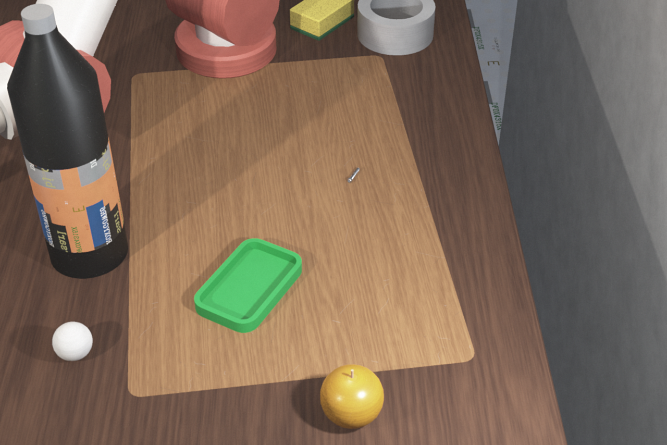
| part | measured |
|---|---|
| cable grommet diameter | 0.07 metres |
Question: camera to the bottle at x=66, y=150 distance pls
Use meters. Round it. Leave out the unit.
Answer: 1.04

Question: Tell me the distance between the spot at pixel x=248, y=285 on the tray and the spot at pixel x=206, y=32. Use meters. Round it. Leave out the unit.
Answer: 0.45

